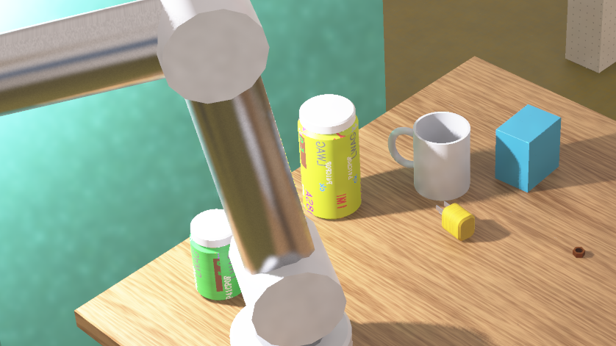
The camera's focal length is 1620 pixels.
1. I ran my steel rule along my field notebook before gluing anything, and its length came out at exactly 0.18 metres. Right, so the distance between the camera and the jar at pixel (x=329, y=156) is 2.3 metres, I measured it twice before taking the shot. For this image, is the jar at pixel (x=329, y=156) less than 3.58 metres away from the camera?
yes
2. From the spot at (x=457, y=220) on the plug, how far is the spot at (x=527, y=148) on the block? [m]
0.16 metres
